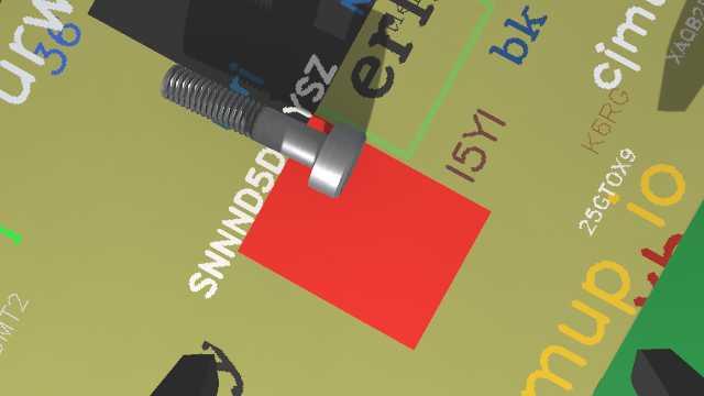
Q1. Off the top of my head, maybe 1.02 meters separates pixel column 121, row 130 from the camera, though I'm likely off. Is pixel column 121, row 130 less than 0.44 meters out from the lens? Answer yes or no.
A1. yes

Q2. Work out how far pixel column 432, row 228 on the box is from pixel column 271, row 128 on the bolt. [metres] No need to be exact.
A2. 0.04 meters

